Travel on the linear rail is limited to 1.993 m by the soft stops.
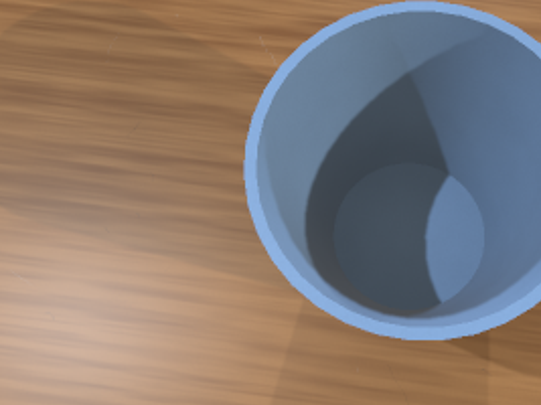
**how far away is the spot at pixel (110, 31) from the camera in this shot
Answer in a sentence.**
The distance between the lens and the spot at pixel (110, 31) is 0.271 m.

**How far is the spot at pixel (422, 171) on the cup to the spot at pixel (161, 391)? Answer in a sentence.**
Going straight from the spot at pixel (422, 171) on the cup to the spot at pixel (161, 391) covers 0.125 m.

